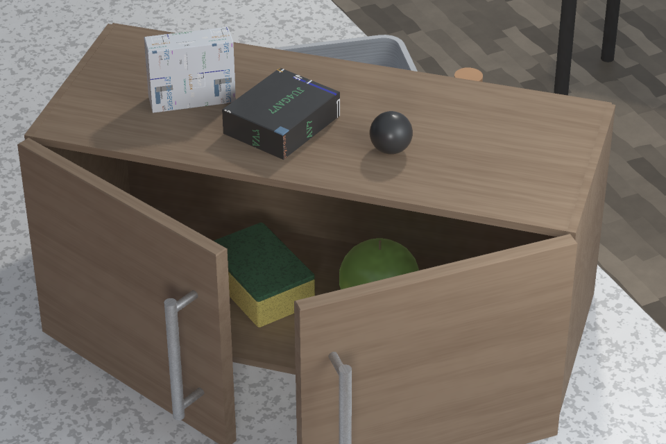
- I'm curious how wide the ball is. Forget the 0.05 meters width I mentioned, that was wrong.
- 0.04 meters.
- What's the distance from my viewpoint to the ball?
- 1.63 meters.
